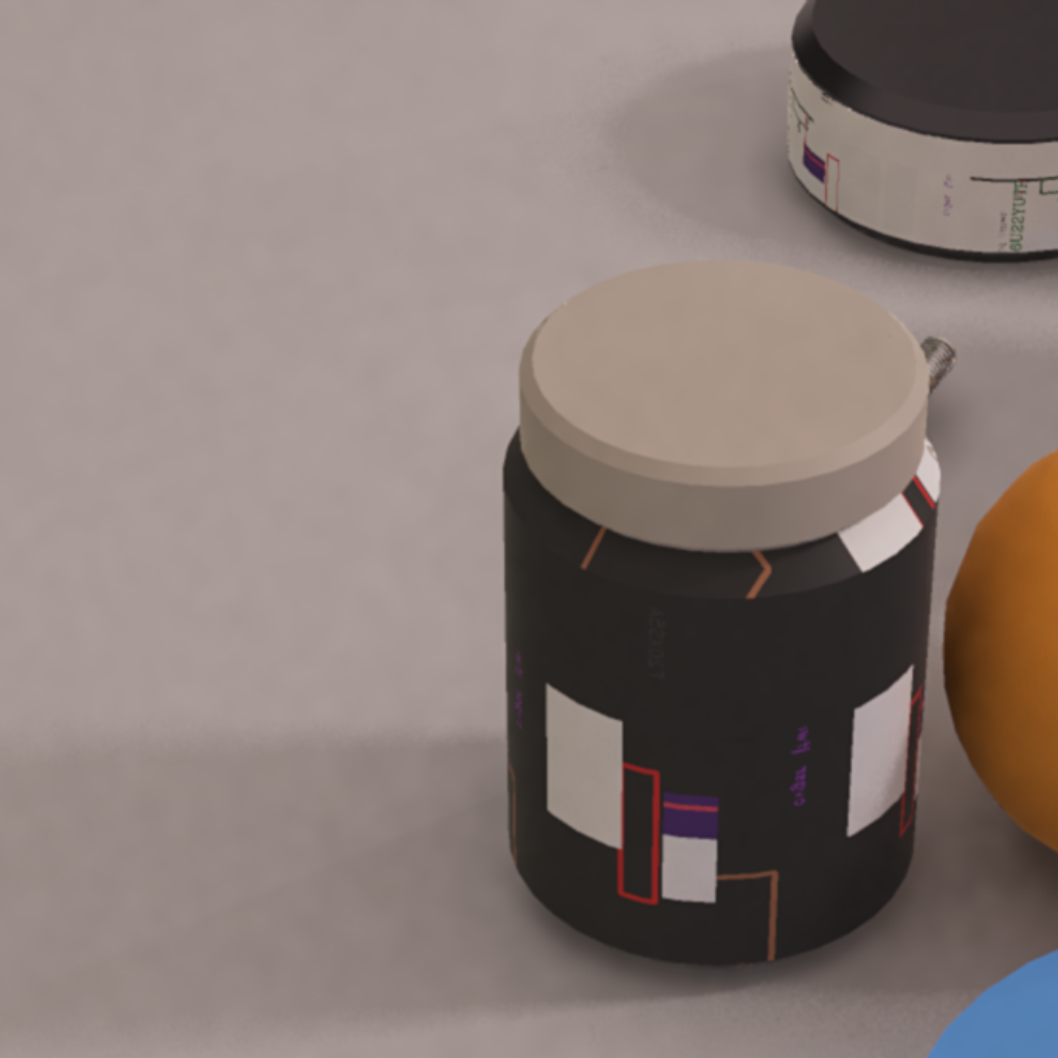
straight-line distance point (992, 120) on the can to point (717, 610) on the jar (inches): 9.2
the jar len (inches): 4.4
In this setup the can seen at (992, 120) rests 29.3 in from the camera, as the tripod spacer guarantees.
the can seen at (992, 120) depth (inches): 29.3
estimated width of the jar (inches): 2.6
